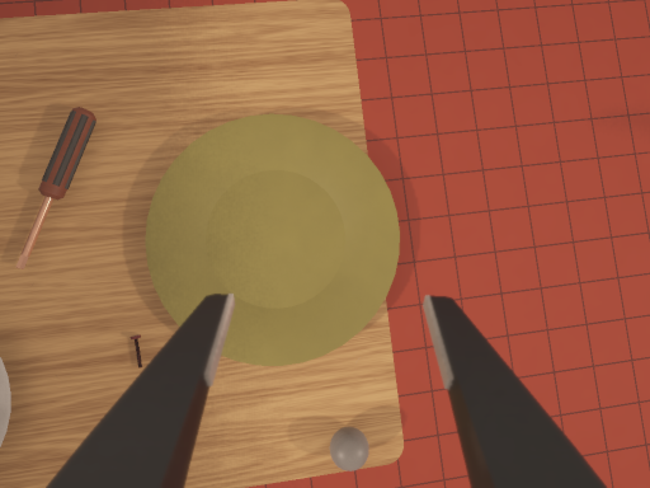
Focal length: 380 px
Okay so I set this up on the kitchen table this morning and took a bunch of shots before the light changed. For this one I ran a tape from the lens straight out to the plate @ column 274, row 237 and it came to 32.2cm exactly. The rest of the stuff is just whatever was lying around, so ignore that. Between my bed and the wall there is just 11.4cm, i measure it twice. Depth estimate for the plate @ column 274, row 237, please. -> 32.2cm
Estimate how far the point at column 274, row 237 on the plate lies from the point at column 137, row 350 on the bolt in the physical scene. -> roughly 14.4cm
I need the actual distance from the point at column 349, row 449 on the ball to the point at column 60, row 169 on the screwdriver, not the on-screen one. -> roughly 31.5cm
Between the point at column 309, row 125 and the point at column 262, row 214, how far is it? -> roughly 8.5cm
